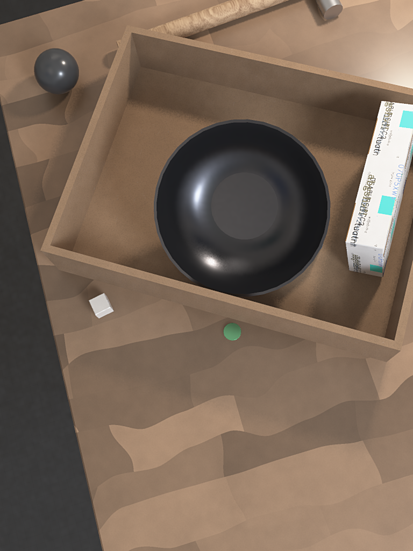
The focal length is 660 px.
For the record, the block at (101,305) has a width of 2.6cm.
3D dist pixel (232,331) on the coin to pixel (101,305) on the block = 19.7cm
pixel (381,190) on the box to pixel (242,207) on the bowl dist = 19.6cm
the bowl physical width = 23.8cm
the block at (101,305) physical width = 2.6cm
